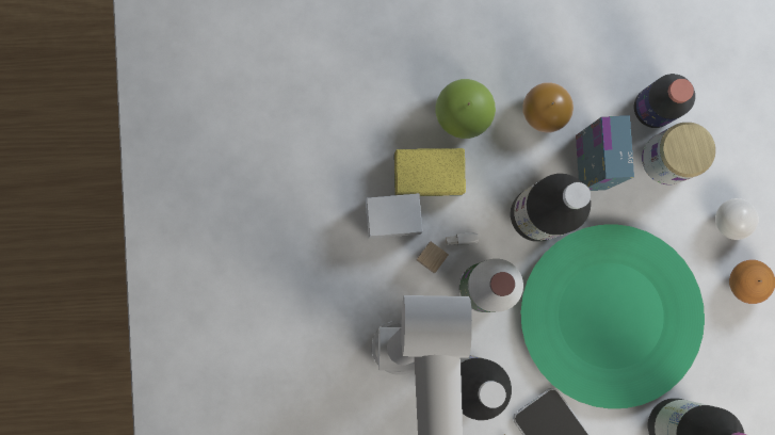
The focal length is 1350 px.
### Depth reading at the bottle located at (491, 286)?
roughly 1.66 metres

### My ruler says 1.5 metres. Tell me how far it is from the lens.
1.5 metres

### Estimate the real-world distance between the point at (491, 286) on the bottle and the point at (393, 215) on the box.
roughly 0.2 metres

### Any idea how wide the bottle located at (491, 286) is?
roughly 0.06 metres

